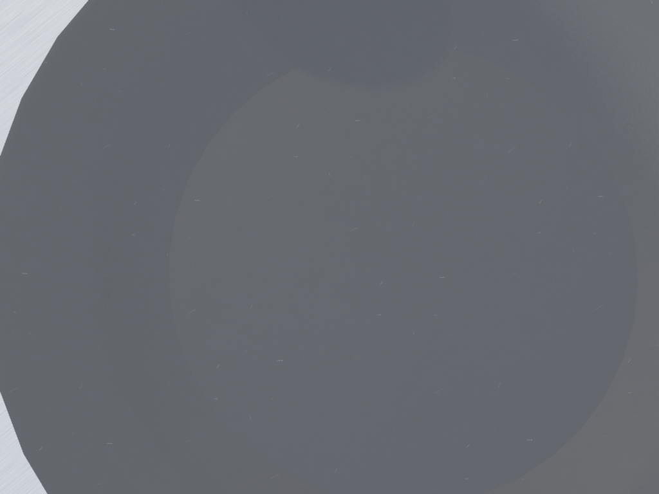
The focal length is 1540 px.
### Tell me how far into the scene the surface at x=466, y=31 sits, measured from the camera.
around 506 mm

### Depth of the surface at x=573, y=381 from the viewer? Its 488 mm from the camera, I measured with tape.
488 mm

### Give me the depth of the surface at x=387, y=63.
around 506 mm

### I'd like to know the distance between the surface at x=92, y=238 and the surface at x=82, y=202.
around 12 mm

